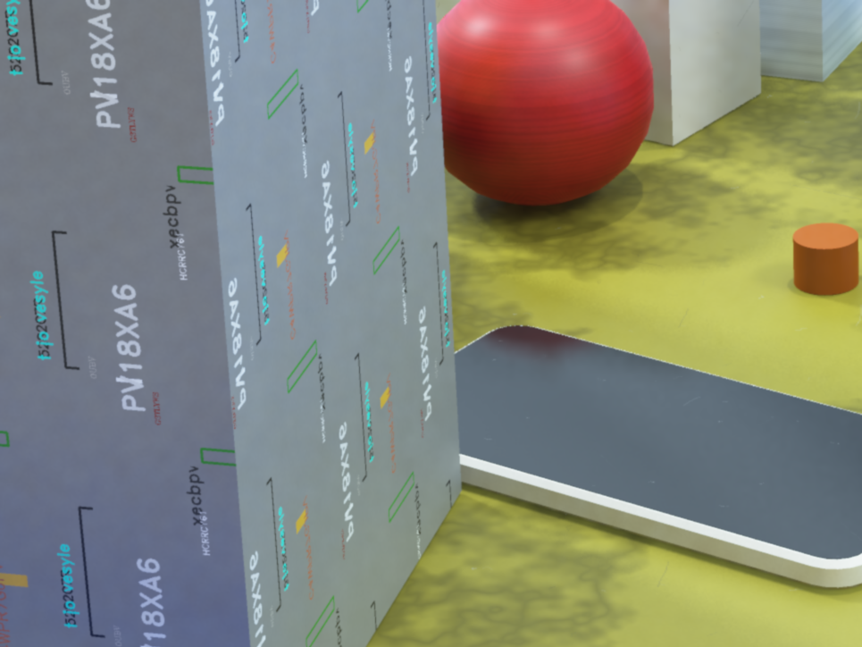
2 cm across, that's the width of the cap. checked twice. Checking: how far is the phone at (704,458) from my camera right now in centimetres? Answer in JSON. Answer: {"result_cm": 124.1}
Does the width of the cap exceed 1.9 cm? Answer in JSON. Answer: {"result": true}
